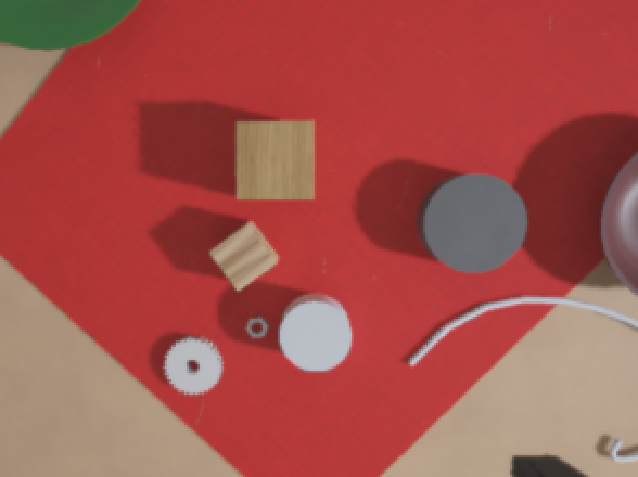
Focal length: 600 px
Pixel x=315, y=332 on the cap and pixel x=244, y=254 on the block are 67 mm apart.
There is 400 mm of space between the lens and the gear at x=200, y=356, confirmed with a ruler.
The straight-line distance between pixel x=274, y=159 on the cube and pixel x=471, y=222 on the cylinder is 125 mm.
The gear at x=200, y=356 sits 400 mm from the camera.
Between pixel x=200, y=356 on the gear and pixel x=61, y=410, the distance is 116 mm.
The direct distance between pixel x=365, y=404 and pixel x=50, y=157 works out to 277 mm.
